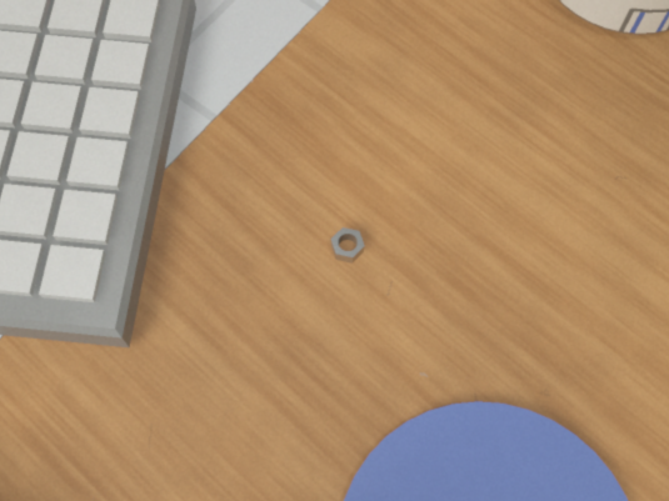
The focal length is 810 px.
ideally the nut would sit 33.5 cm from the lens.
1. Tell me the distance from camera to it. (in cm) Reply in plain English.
26.3 cm, roughly.
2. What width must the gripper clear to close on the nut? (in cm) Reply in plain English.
Around 1 cm across.
